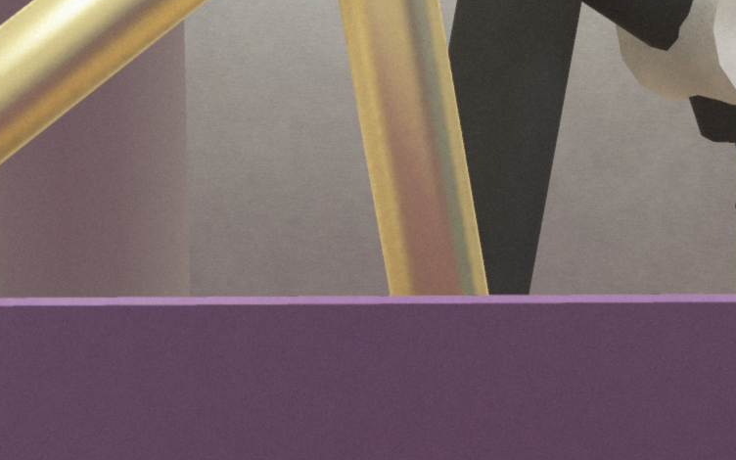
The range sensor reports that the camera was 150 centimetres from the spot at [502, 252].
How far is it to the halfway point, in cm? 75 centimetres
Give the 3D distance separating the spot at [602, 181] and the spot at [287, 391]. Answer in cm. About 173 centimetres
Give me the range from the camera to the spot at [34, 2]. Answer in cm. About 116.2 centimetres
